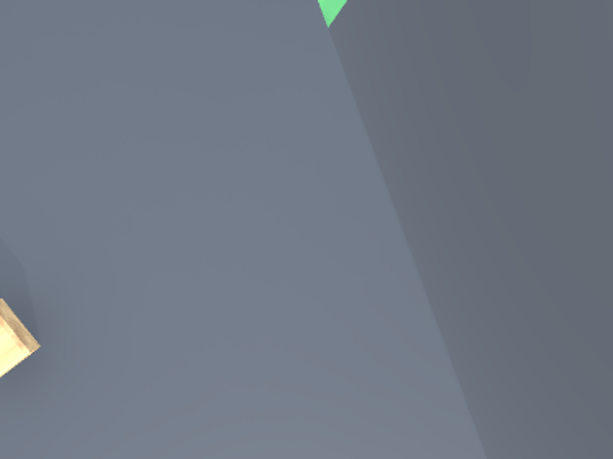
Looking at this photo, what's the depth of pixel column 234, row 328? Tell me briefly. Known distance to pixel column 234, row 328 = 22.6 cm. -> 22.6 cm from the camera.
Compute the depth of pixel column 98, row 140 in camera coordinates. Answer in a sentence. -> The camera is 22 cm from pixel column 98, row 140.
